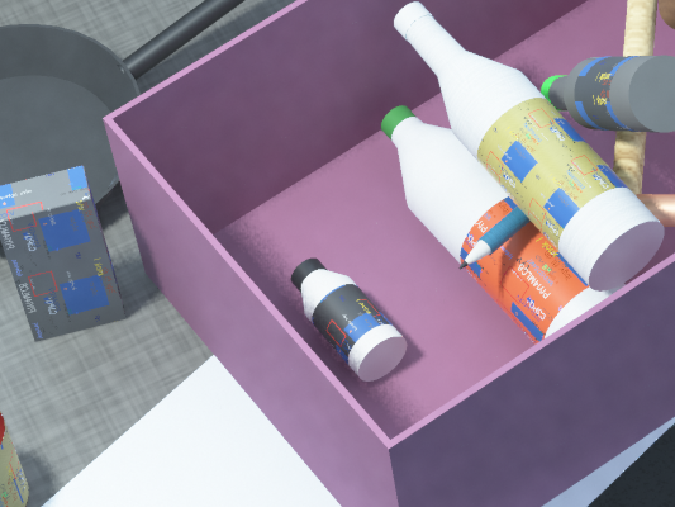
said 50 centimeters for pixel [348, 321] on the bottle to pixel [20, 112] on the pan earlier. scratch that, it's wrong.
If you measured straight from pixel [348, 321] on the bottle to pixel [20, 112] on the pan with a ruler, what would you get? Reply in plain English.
Estimated: 42 centimeters.
